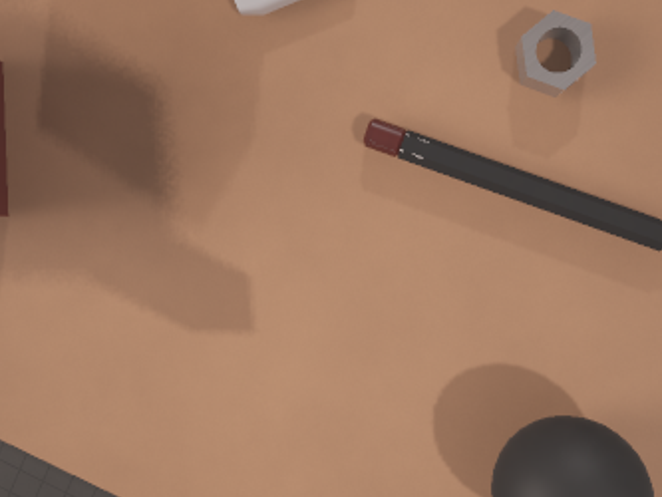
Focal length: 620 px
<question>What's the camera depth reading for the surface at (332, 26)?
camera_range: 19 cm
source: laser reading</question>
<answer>19 cm</answer>
